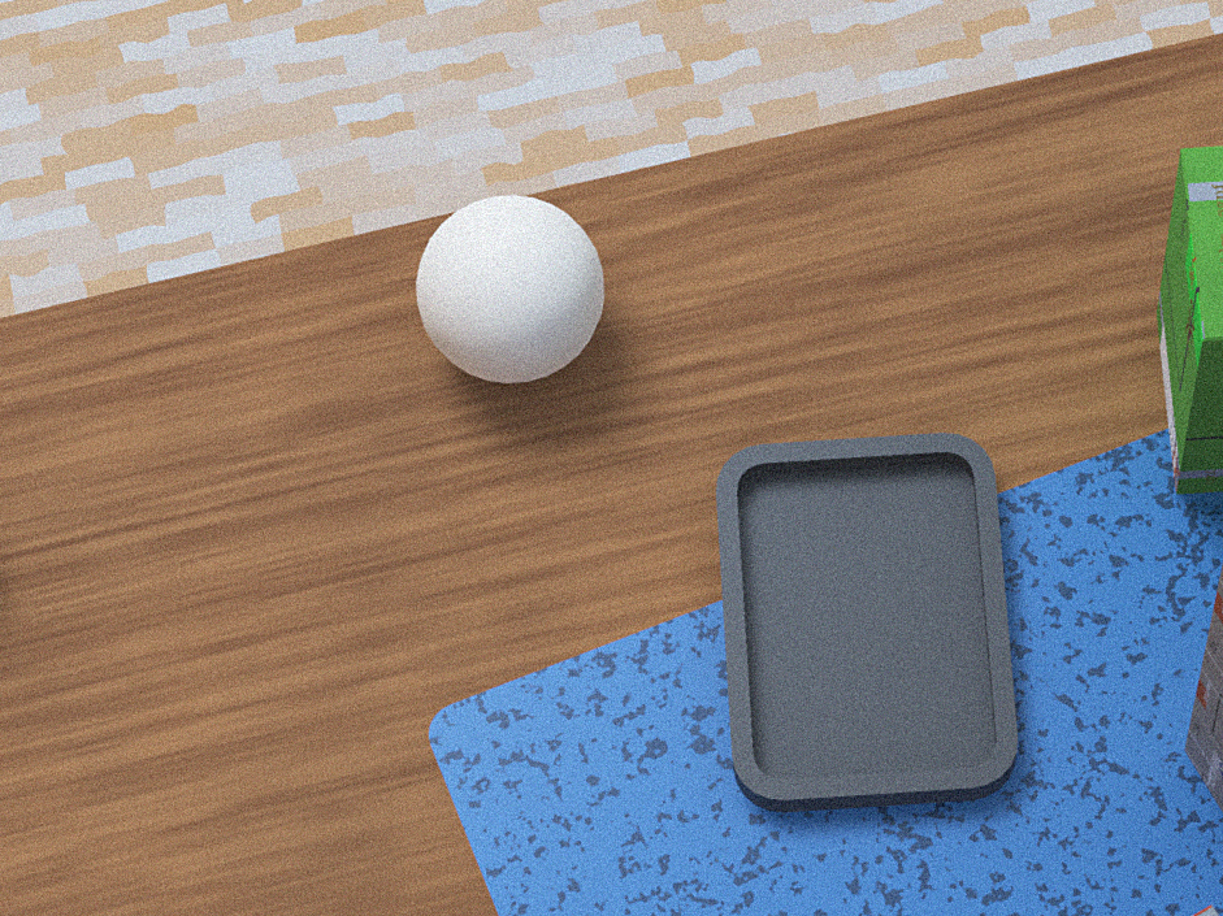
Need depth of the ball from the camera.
Roughly 1.3 meters
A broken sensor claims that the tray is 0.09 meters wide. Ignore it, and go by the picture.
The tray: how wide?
Roughly 0.08 meters
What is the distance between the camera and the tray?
Roughly 1.31 meters
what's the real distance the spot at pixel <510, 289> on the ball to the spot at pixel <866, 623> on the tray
Roughly 0.15 meters
